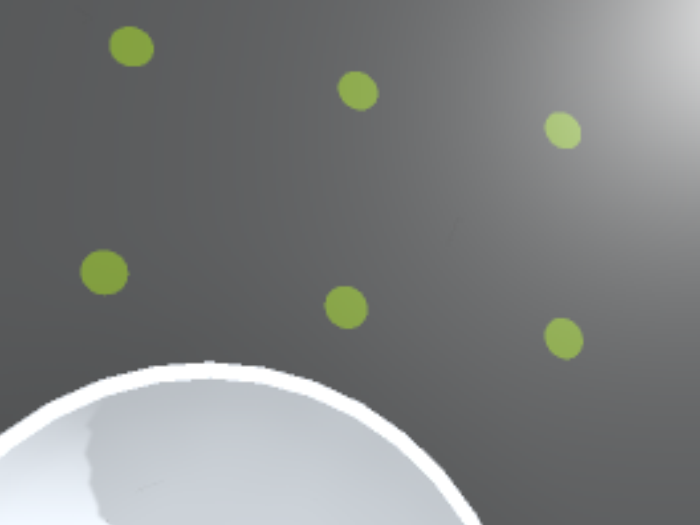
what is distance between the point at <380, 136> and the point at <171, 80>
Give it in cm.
4.8cm.
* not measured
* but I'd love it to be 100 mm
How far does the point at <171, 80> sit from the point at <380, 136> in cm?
4.8cm.
